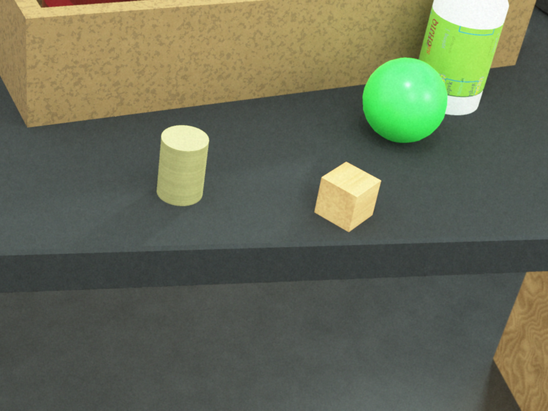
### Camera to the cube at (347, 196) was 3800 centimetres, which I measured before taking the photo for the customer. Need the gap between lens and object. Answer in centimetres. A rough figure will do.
3800 centimetres can't be right. It looks like about 55 centimetres.

